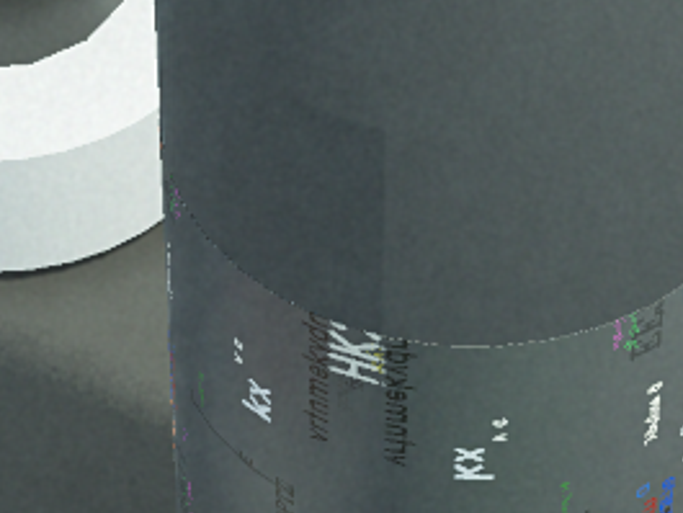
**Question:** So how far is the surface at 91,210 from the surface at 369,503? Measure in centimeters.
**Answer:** 17.8

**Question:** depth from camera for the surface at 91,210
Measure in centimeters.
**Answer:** 68.8

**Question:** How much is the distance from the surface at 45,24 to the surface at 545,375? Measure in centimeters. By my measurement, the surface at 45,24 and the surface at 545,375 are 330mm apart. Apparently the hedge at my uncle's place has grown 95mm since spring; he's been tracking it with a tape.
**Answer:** 33

